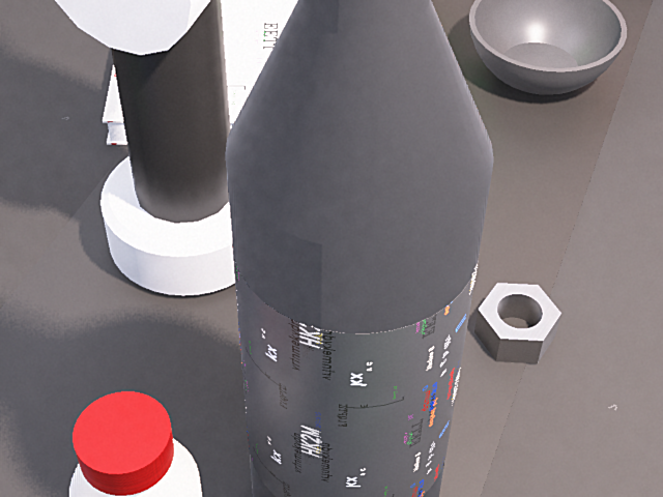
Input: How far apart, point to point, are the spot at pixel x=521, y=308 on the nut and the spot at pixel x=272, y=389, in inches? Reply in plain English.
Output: I get 7.4 inches.
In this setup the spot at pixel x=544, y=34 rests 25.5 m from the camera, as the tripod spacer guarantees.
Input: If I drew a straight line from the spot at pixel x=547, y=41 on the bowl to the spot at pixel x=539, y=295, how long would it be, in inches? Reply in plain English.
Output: That's roughly 8.2 inches.
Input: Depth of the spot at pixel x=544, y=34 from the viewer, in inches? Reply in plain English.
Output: 25.5 m can't be right. It looks like about 25.5 inches.
